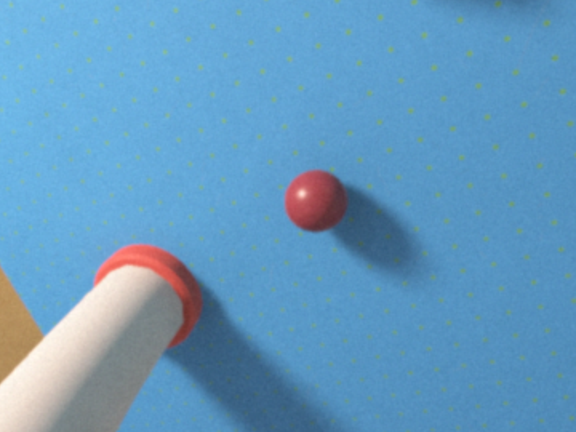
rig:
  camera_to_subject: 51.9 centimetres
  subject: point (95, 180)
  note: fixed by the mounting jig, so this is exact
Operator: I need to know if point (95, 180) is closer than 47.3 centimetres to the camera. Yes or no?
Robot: no
